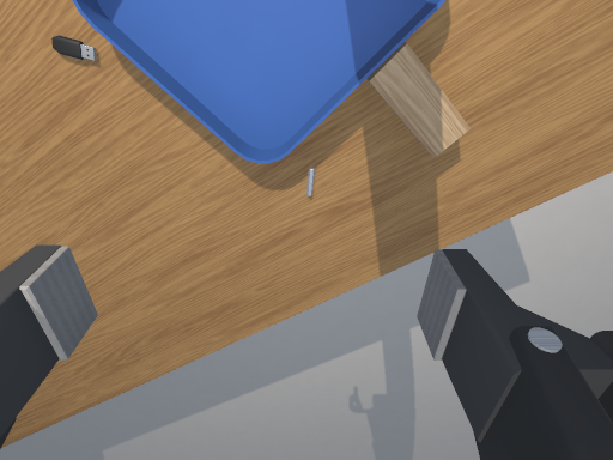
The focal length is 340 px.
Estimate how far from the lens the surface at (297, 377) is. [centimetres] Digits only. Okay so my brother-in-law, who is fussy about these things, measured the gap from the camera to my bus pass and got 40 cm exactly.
172.6

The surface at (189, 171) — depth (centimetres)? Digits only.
41.9

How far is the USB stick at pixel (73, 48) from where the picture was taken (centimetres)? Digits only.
33.8

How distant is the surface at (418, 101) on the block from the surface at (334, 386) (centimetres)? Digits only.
171.3

